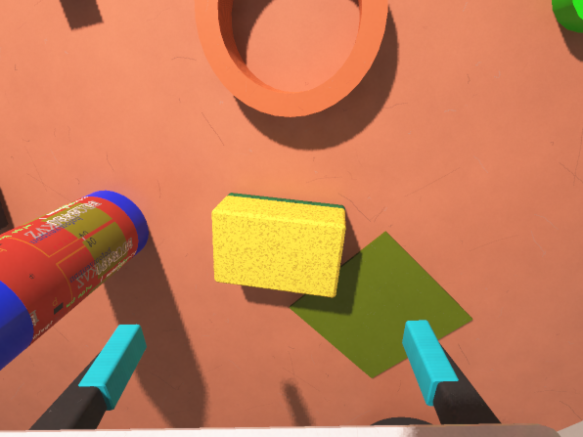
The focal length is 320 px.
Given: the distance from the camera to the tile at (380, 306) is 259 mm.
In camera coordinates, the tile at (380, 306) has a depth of 259 mm.
